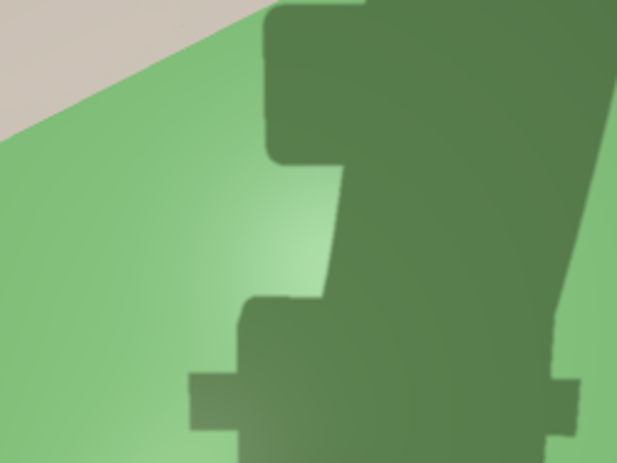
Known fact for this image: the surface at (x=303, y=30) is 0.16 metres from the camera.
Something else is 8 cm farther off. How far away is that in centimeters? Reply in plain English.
That comes to 24 cm.
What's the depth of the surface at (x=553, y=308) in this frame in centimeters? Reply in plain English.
The camera is 16 cm from the surface at (x=553, y=308).
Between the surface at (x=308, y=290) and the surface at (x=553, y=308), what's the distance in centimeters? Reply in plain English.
It comes to 7.1 cm.
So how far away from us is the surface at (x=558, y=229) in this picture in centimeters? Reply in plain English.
That's 15.8 cm.
